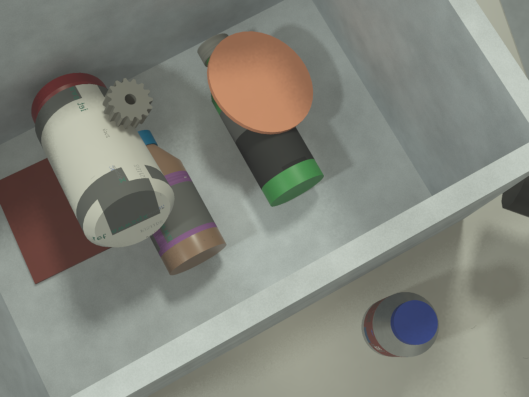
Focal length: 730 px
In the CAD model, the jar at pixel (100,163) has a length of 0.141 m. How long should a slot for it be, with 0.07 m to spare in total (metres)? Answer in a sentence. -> That would be 0.211 m.
